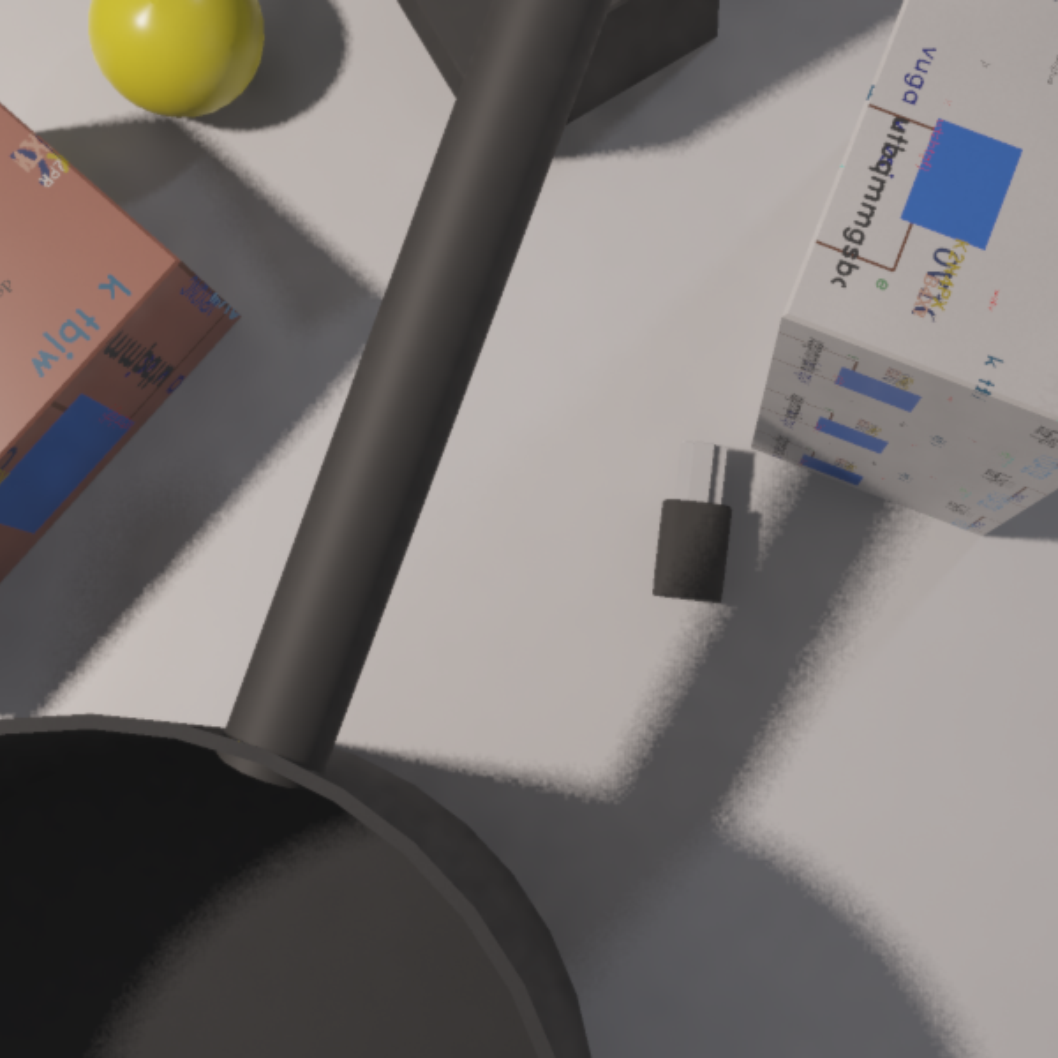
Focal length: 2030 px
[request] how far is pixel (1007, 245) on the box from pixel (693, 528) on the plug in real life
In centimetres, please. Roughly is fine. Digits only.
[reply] 17
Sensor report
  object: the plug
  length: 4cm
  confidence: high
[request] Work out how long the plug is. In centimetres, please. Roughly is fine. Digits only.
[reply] 4
